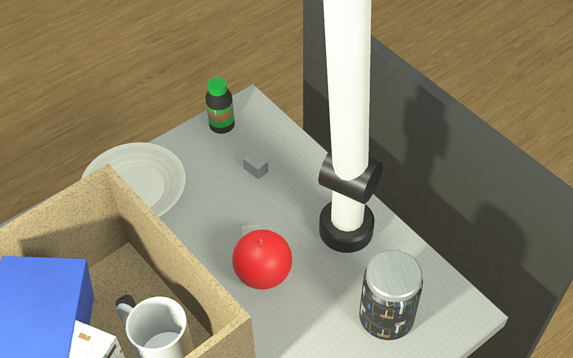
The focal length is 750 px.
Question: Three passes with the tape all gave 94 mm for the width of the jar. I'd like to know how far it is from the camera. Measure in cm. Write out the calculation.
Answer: True size = 9.4 cm (given)
Edge pixels: (361, 290), (419, 299)
Size in pixels = sqrt((419 - 361)^2 + (299 - 290)^2) = 59 px
Distance = focal length * true size / size in pixels = 750 * 9.4 / 59 = 119.5 cm
